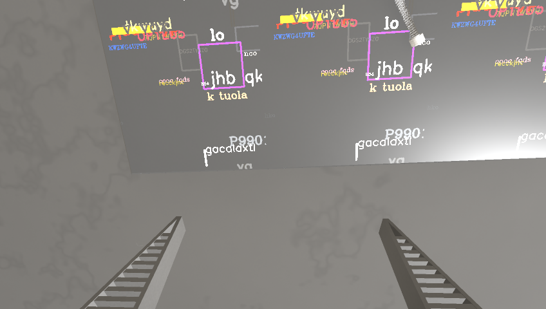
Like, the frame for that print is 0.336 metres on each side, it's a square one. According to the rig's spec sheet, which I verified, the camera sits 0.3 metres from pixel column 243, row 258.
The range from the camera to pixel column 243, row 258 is 0.3 metres.
